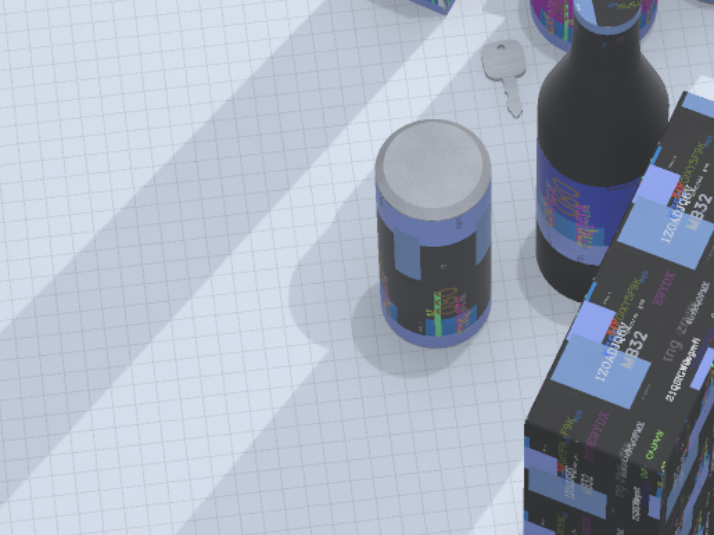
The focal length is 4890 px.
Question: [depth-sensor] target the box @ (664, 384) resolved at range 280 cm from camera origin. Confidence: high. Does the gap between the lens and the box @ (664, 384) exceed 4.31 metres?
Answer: no

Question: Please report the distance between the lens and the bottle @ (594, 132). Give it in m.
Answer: 2.98 metres

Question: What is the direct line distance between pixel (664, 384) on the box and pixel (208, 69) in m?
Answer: 0.56 metres

